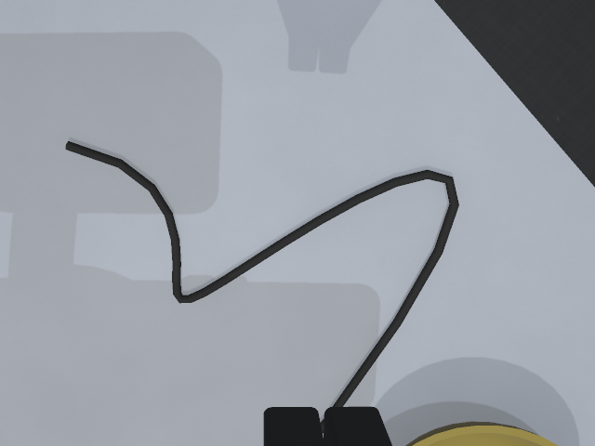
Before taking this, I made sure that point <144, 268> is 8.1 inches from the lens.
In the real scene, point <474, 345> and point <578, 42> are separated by 4.4 inches, point to point.
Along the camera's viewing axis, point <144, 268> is 8.1 inches out.
